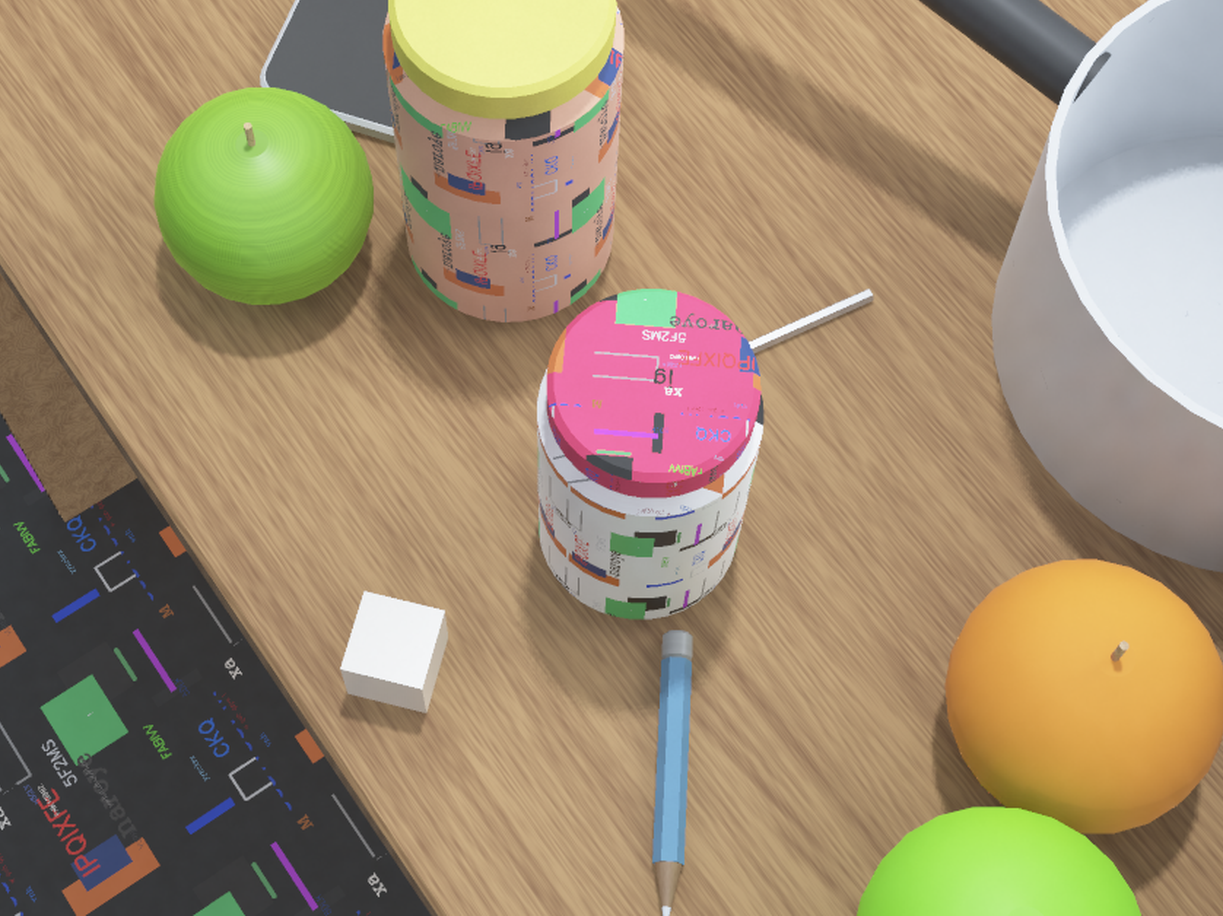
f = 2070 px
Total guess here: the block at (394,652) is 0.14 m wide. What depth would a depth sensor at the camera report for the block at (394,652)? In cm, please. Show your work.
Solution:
Actual span: about 2.8 cm
Edge pixels: (349, 640), (439, 663)
Span in pixels = sqrt((439 - 349)^2 + (663 - 640)^2) = 93 px
Distance from the camera = focal length * actual span / span in pixels = 2070 * 2.8 / 93 = 62.3 cm
